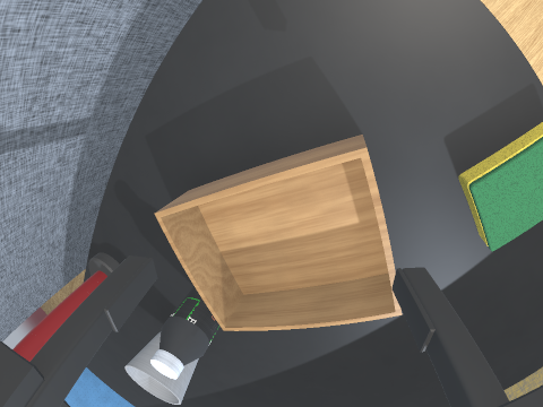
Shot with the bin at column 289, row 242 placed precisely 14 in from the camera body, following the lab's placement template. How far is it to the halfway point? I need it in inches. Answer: That would be 7 in.
